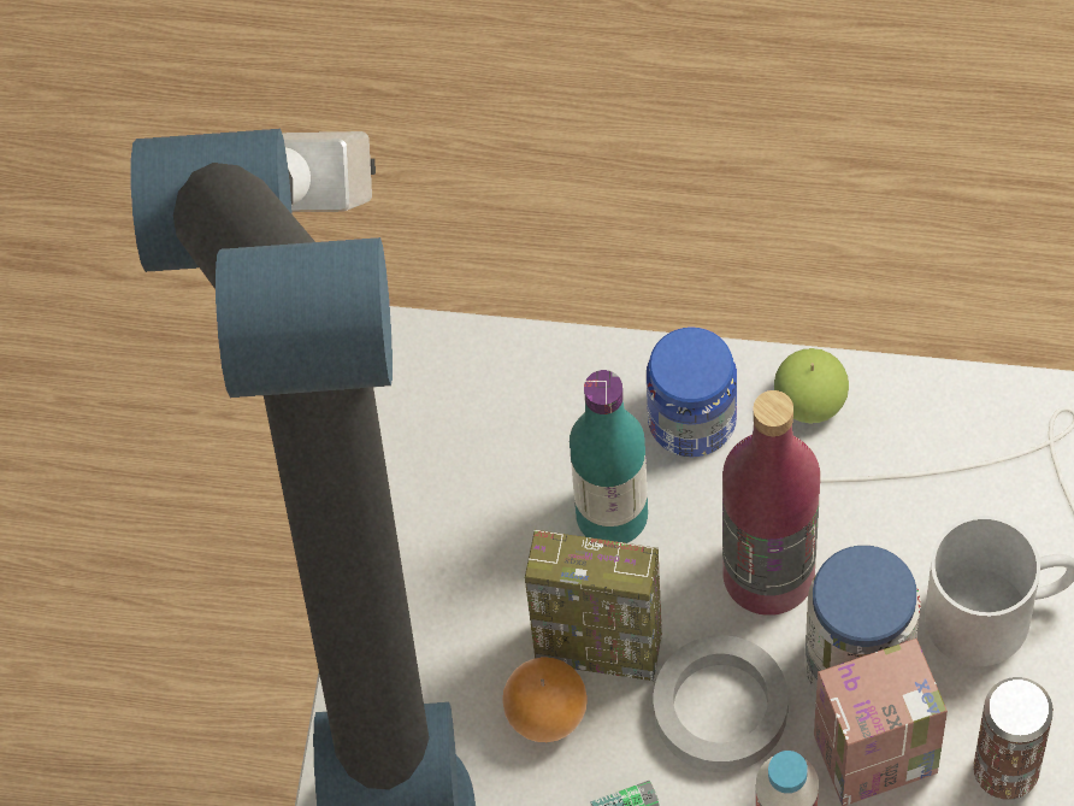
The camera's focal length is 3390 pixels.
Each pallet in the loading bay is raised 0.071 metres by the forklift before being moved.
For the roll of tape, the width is 0.11 metres.
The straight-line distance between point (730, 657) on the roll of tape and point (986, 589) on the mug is 0.22 metres.
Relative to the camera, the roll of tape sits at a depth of 2.73 metres.
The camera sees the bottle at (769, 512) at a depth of 2.6 metres.
